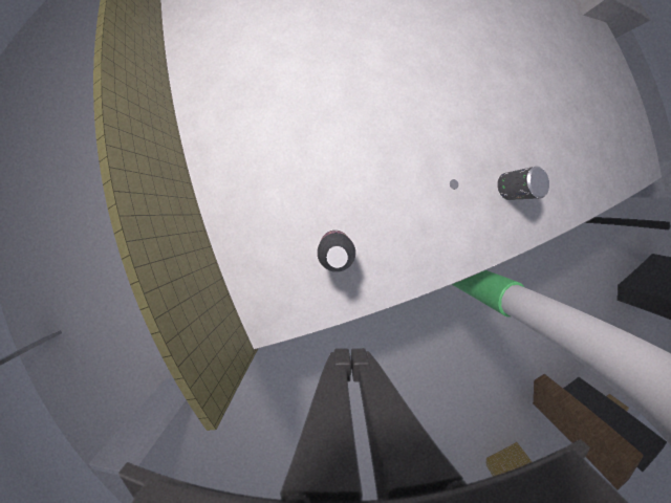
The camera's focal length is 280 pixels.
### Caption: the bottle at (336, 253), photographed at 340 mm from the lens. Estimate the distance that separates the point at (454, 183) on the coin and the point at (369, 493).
2235 mm

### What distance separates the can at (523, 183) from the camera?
387 mm

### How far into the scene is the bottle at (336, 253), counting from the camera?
340 mm

